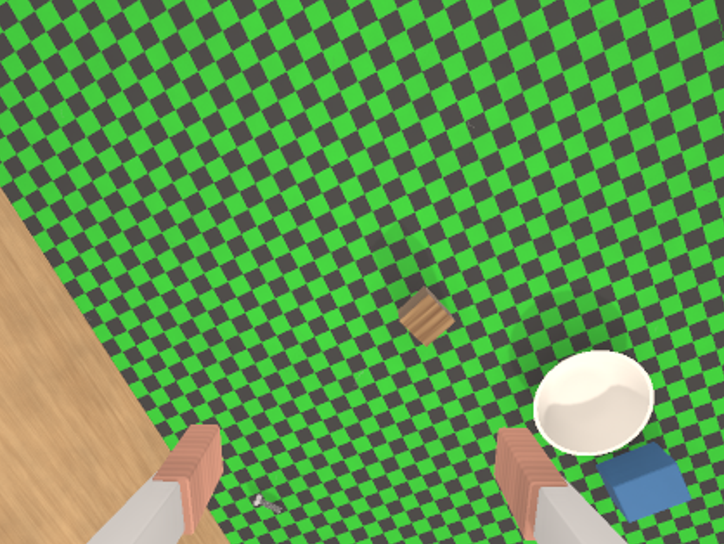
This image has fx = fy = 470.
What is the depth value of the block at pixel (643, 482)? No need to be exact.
36 centimeters
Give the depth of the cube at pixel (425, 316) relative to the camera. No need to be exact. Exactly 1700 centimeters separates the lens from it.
I think there's been a mix-up: it looks like 34 centimeters, not 1700 centimeters.
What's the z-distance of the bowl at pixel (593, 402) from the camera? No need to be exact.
37 centimeters
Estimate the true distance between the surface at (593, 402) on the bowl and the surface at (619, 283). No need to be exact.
10 centimeters
